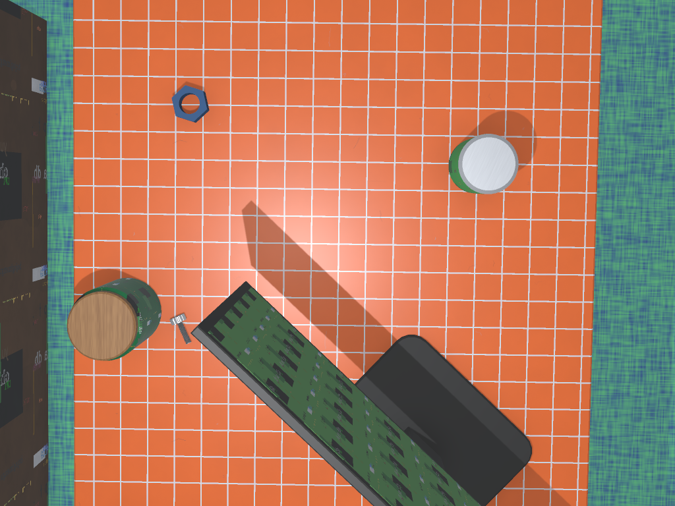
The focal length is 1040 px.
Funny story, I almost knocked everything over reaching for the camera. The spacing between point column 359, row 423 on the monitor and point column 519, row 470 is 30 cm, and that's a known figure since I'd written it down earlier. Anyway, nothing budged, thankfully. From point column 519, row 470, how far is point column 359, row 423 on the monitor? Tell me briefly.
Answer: Straight line: 30 cm.
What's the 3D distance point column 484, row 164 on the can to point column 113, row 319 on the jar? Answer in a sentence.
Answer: It comes to 34.1 cm.
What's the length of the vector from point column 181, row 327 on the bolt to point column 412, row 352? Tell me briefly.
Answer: 22 cm
